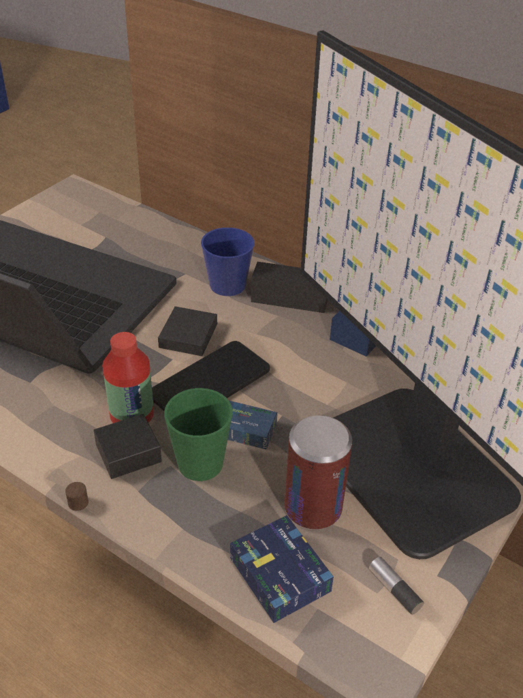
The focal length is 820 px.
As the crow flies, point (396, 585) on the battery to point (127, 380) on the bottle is 15 inches.
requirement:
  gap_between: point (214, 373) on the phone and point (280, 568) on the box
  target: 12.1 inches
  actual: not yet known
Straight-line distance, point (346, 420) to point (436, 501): 6.1 inches.
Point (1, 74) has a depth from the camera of 115.4 inches.
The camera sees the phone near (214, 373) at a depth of 42.6 inches.
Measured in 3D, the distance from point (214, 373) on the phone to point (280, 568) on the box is 12.6 inches.
